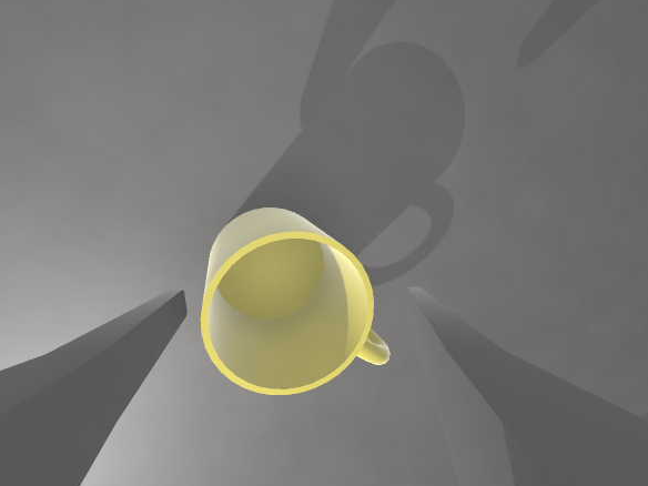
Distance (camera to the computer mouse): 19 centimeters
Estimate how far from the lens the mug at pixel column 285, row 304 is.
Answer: Looks like 23.7 centimeters.
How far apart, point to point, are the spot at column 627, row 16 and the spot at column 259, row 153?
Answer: Close to 29.1 centimeters.
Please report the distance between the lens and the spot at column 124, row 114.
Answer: 19.4 centimeters, roughly.
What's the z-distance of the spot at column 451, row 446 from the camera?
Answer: The spot at column 451, row 446 sits about 9 centimeters away.
